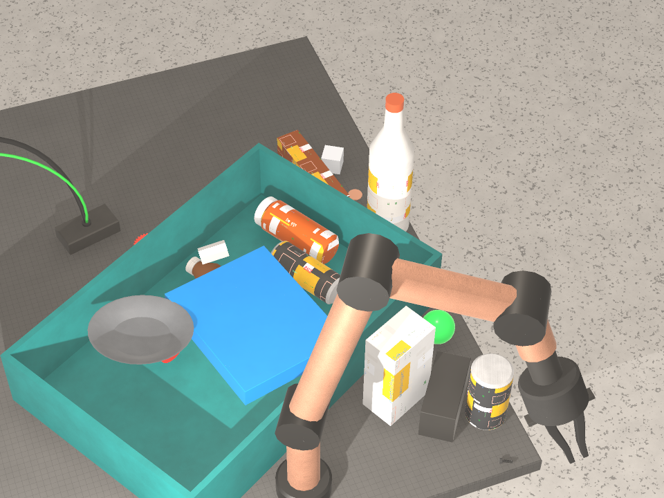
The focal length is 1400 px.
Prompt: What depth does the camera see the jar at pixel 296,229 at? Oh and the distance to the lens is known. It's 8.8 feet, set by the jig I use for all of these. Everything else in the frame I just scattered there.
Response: 8.8 feet.

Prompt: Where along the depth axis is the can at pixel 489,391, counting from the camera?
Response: Approximately 7.8 feet.

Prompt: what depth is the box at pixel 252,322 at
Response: Approximately 8.2 feet.

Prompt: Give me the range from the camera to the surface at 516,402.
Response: Approximately 12.3 feet.

